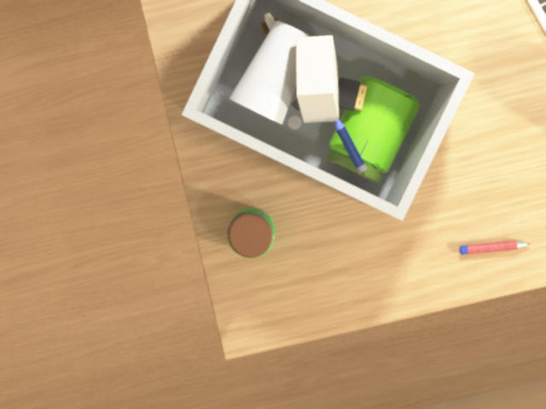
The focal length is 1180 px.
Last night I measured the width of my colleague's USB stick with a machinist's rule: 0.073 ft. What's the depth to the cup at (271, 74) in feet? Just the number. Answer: 4.8
